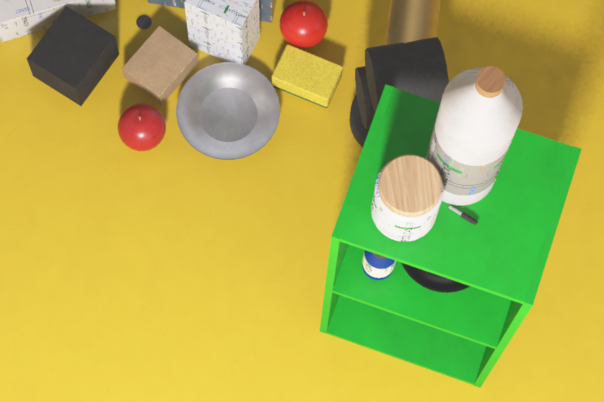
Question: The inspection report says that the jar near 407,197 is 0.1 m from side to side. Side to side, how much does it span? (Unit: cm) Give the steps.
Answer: Real size = 10.0 cm (your figure)
So the width is 10.0 cm.
